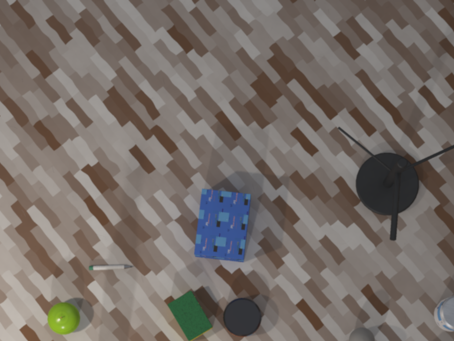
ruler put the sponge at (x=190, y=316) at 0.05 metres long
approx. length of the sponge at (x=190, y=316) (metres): 0.05
